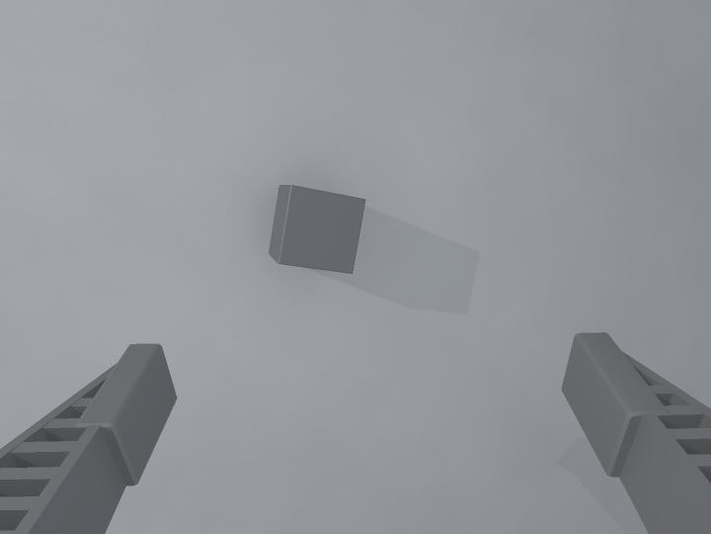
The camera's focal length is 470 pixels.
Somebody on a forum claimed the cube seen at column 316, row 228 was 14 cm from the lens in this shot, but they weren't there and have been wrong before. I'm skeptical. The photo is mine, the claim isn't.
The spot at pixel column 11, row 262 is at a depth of 15 cm.
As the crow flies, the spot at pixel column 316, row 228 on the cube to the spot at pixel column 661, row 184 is 18 cm.
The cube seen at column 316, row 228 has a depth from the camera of 15 cm.
